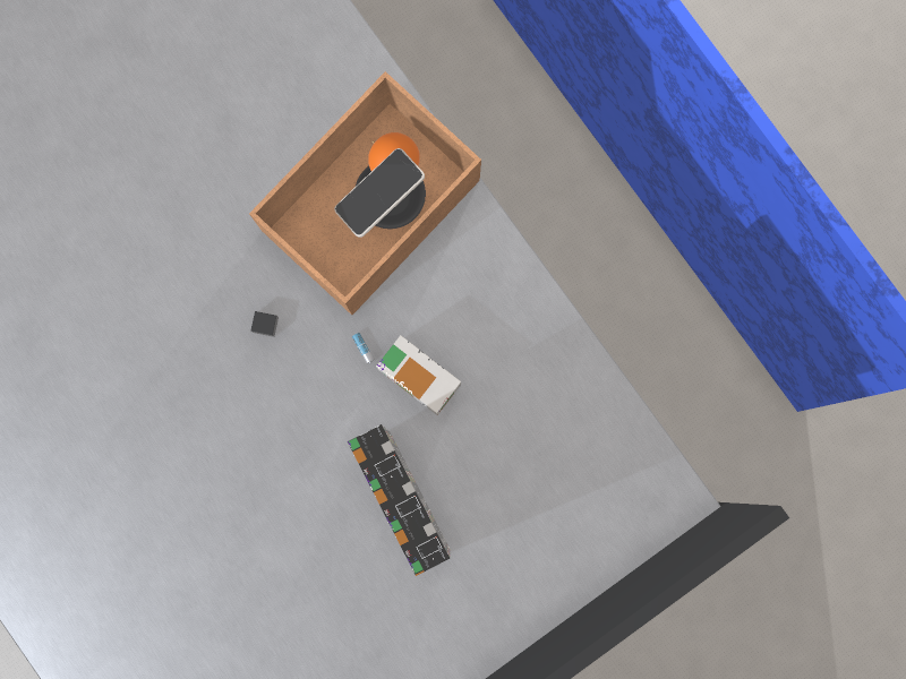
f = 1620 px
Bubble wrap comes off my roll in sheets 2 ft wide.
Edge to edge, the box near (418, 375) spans 0.2 ft.
